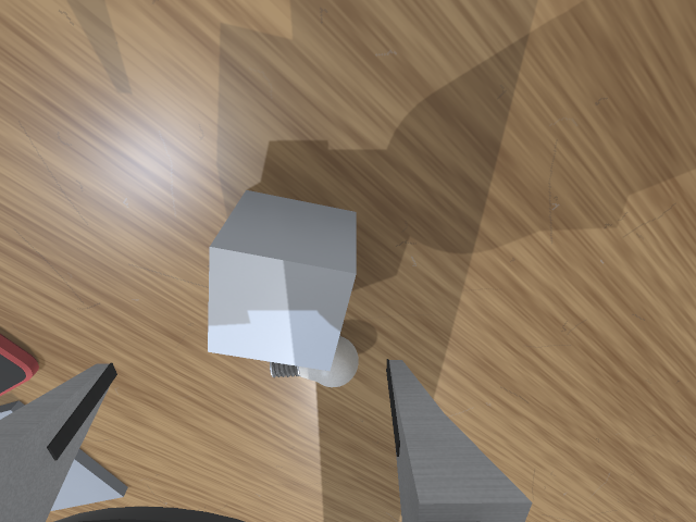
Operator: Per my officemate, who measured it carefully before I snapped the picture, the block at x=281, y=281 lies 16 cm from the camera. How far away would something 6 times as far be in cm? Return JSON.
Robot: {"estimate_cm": 96}
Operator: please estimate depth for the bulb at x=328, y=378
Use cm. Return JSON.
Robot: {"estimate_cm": 23.2}
